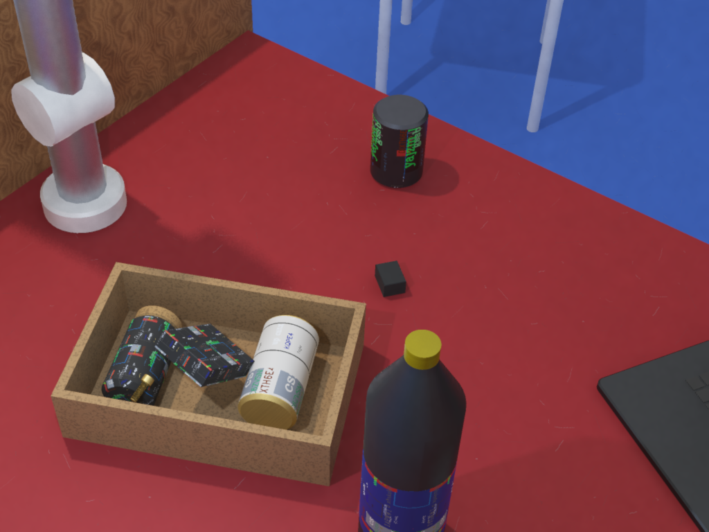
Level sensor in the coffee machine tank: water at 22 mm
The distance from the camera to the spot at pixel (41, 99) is 1245 mm.
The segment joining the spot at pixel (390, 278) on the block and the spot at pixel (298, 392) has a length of 228 mm.
